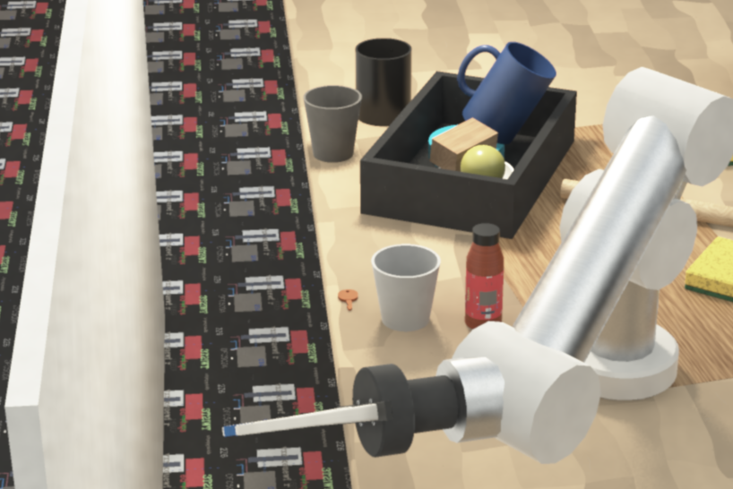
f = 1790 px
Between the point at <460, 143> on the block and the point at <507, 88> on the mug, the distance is 0.4 ft.
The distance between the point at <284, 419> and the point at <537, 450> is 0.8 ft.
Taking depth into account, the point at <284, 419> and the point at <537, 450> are 0.8 ft apart.
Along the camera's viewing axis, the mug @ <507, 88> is 8.1 ft out.
